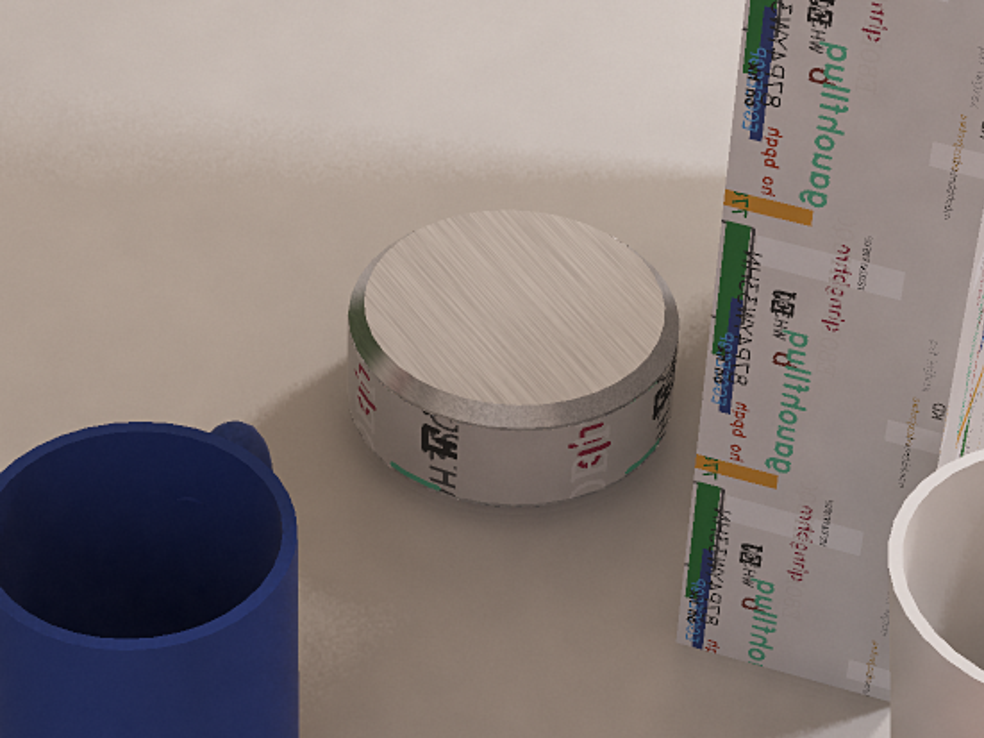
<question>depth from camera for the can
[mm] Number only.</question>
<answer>803</answer>
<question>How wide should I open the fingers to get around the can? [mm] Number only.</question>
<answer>83</answer>
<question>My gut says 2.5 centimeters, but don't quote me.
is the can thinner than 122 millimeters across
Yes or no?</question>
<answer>Yes.</answer>
